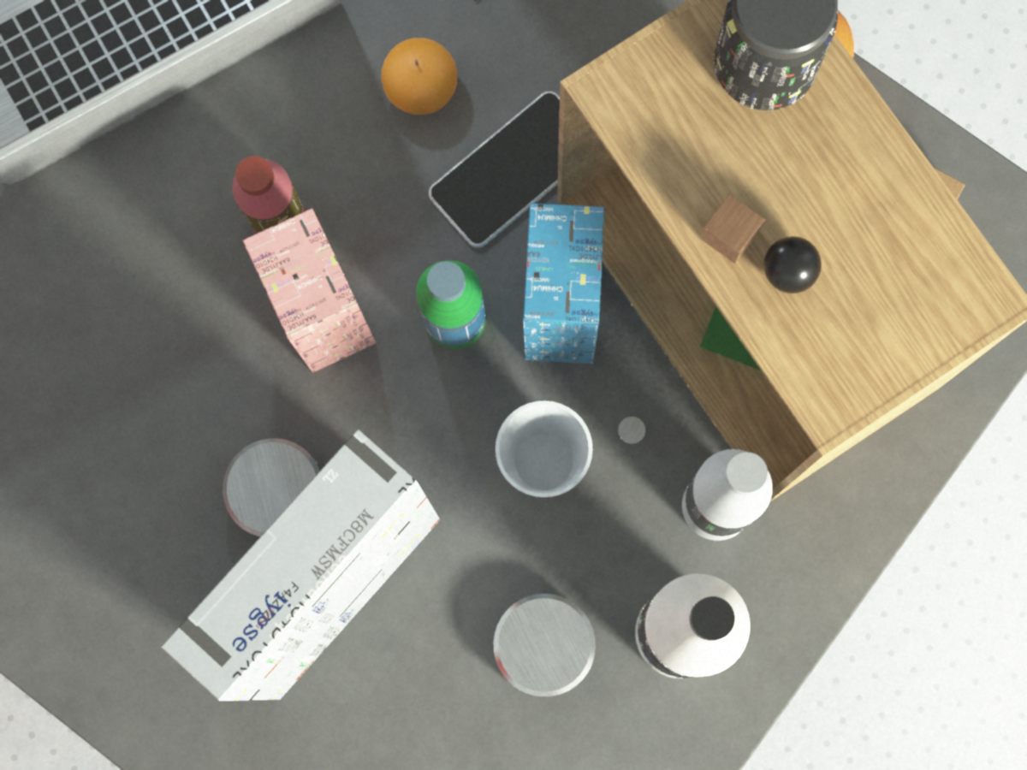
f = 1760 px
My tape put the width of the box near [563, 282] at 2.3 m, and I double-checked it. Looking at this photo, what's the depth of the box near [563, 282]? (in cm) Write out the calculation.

2.3 m can't be right, so I'll go by the picture.
Real span: about 5.8 cm
Edge pixels: (526, 281), (600, 285)
Apparent span = sqrt((600 - 526)^2 + (285 - 281)^2) = 74 px
Distance = focal length * real span / apparent span = 1760 * 5.8 / 74 = 137.9 cm
